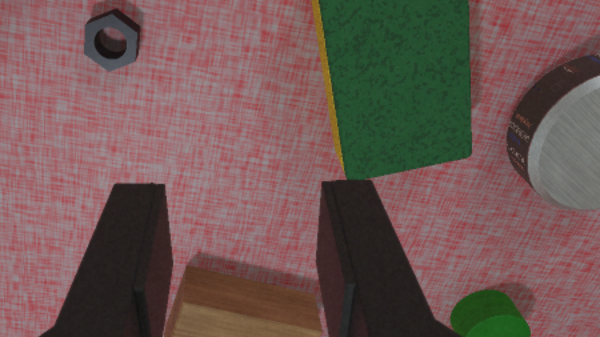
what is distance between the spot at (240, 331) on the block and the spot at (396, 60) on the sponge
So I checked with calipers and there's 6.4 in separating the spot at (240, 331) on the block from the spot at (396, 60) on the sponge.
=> 6.4 in
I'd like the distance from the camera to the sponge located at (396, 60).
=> 9.4 in
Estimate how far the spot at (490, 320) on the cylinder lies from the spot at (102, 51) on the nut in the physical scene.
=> 10.1 in
